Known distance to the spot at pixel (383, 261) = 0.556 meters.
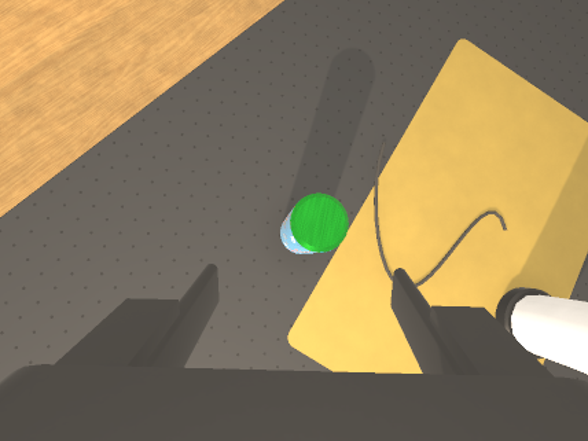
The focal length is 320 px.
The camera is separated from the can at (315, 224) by 0.373 meters.
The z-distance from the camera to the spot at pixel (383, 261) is 0.556 meters.
